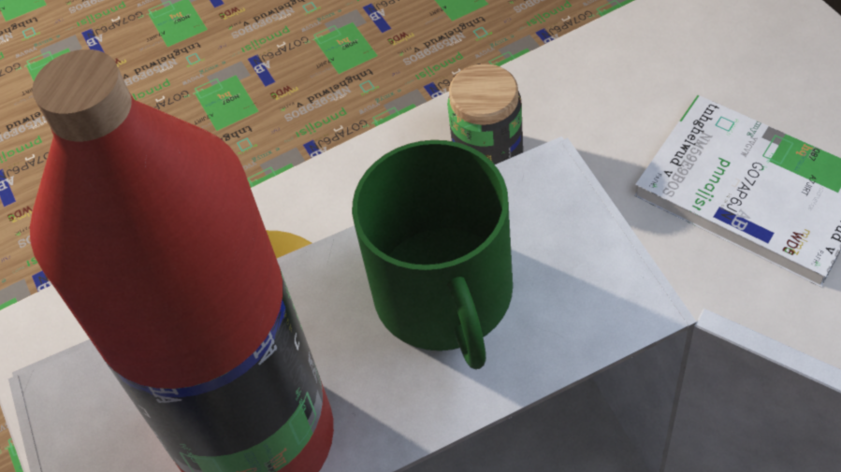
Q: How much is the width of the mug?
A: Approx. 8.3 centimetres.
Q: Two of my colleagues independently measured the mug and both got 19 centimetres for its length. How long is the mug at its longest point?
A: 19 centimetres.
